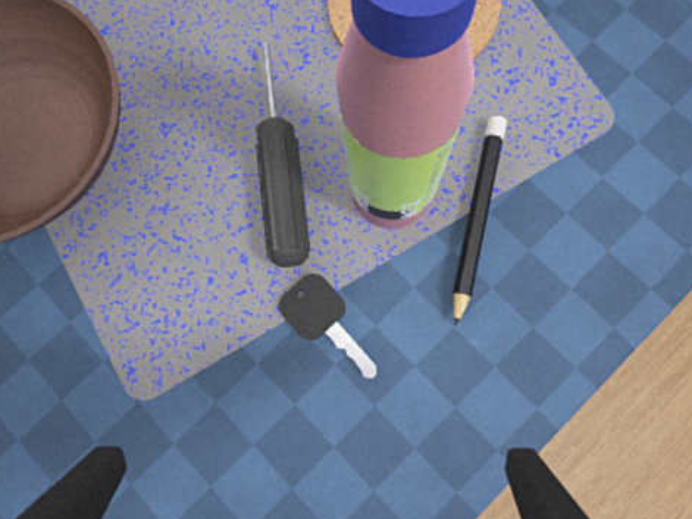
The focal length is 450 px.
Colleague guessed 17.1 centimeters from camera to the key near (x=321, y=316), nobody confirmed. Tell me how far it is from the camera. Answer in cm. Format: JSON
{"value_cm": 21.2}
